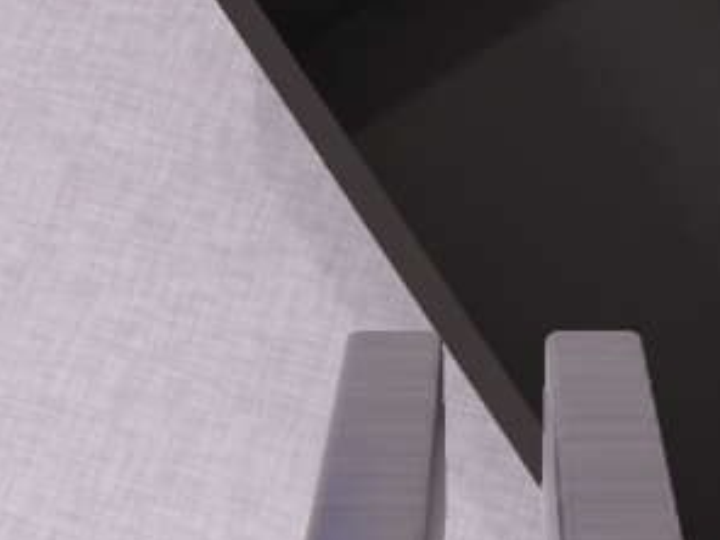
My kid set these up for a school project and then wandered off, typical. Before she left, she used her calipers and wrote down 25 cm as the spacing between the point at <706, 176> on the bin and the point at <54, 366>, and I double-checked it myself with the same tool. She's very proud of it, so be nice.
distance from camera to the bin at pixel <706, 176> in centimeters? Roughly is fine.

42 cm

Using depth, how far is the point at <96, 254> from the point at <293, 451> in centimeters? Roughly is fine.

11 cm

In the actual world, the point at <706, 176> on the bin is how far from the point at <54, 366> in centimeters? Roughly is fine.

25 cm

